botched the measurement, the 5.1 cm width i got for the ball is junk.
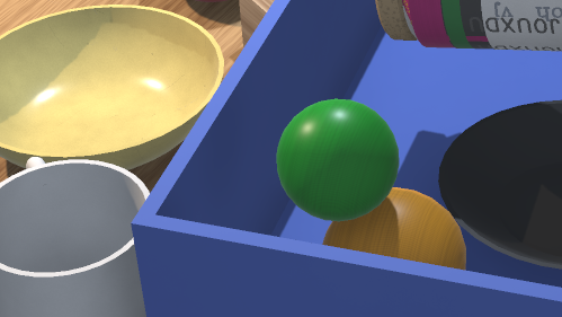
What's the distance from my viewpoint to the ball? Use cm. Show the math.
Physical span ≈ 5.4 cm
Endpoints: (277, 160), (398, 160)
Apparent span = 398 − 277 = 121 px
Focal length ≈ 1390 px
Depth = focal length × physical span / apparent span = 1390 × 5.4 / 121 = 62.0 cm
